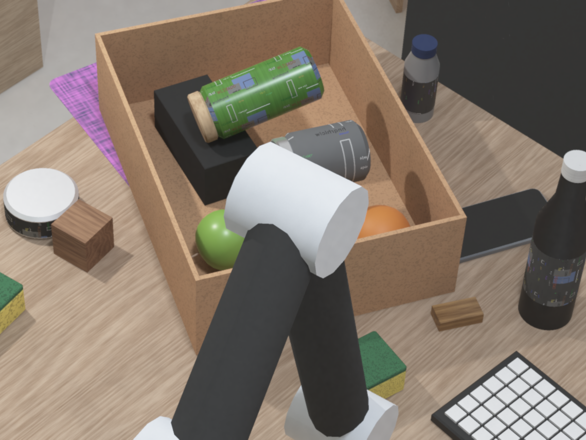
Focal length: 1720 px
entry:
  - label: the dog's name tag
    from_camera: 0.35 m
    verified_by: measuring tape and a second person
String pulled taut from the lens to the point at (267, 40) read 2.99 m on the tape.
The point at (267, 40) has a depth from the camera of 2.99 m.
